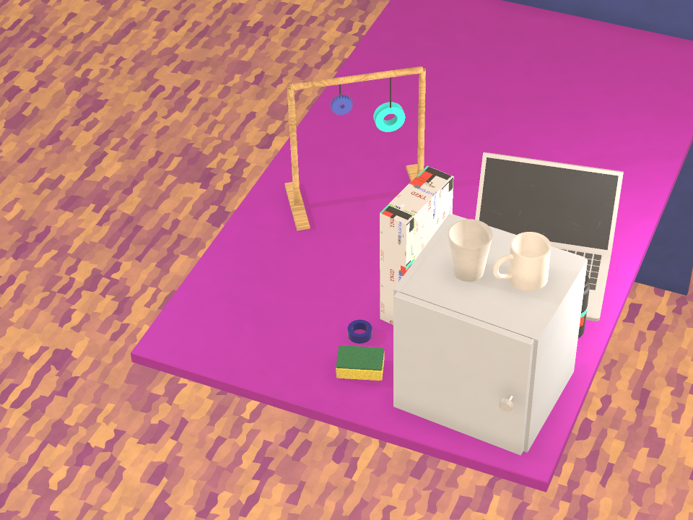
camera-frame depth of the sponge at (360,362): 2.96 m.
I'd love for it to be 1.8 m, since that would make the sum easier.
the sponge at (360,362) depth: 2.96 m.
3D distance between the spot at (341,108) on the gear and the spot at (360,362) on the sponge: 0.58 m.
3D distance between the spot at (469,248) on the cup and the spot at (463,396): 0.31 m.
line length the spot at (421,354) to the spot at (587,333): 0.45 m.
